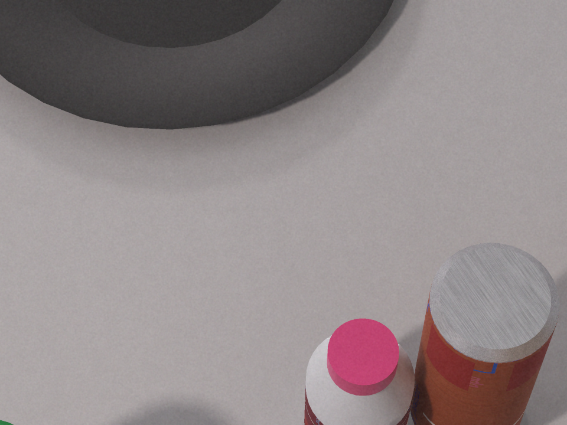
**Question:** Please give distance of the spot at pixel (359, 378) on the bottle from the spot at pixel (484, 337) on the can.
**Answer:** Approximately 5.7 centimeters.

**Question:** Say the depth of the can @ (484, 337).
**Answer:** Approximately 71.9 centimeters.

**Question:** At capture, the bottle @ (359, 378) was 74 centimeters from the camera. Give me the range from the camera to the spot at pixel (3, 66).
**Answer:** Approximately 90.9 centimeters.

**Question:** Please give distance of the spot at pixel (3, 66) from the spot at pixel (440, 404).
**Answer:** Approximately 29.3 centimeters.

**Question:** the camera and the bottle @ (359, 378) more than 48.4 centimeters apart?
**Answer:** Yes.

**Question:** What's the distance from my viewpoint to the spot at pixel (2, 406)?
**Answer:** Approximately 84.5 centimeters.

